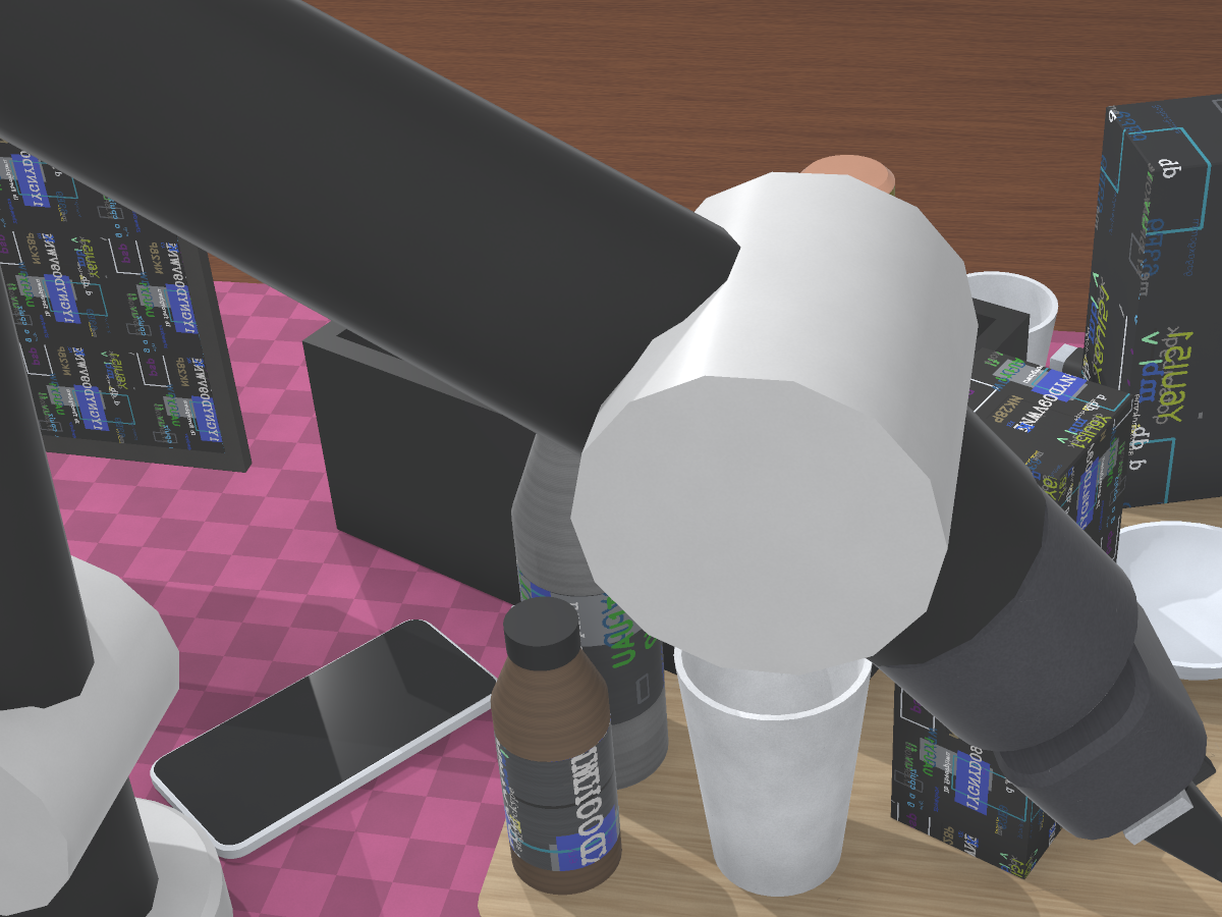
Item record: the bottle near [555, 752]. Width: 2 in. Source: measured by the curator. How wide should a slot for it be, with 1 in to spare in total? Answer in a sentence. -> That comes to 3 in.
